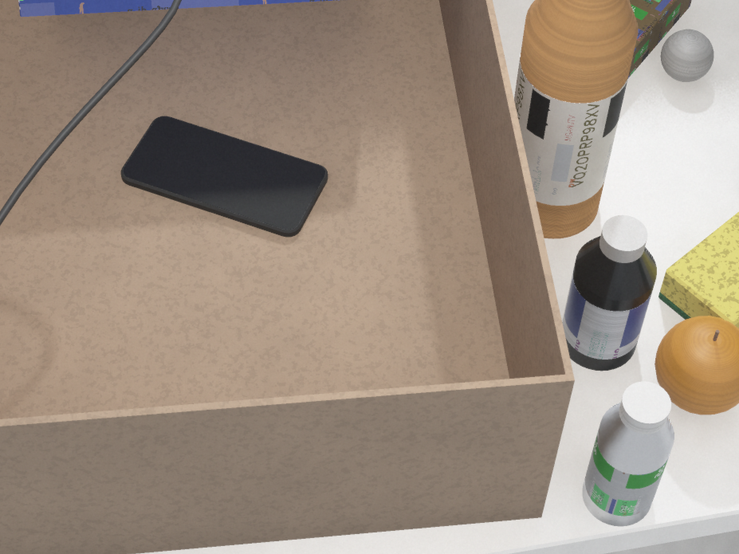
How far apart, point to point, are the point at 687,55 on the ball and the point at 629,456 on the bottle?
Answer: Around 41.1cm
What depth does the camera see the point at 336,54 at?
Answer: Around 124.6cm
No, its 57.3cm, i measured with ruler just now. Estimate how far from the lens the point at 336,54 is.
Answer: 57.3cm
